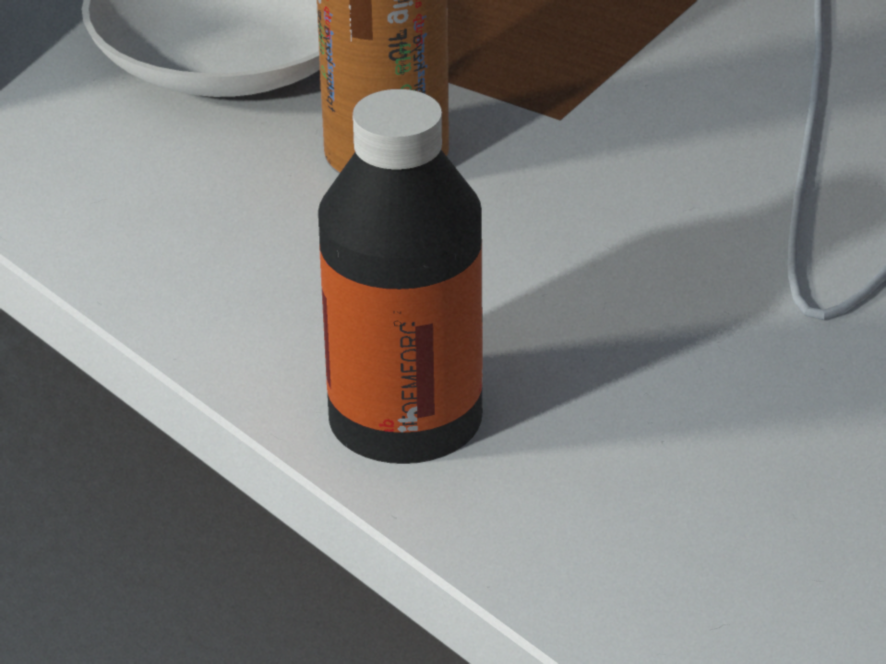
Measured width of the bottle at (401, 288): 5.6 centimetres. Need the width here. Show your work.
Real span = 5.6 cm (given)
Answer: 5.6 cm
